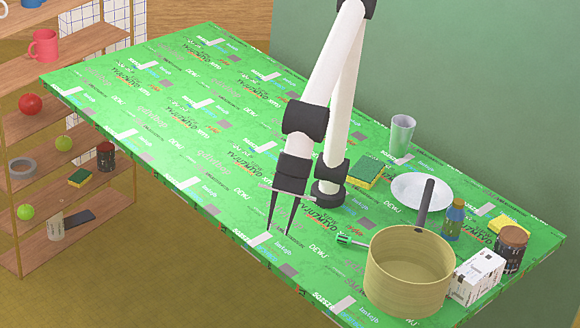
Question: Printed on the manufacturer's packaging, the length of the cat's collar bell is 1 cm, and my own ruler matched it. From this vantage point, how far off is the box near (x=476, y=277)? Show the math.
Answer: True span ≈ 15.6 cm
Edges: (450, 296), (501, 257)
Span in pixels = √((501 − 450)² + (296 − 257)²) = 64 px
Focal length ≈ 830 px
Depth = focal length × true span / span in pixels = 830 × 15.6 / 64 = 202.3 cm
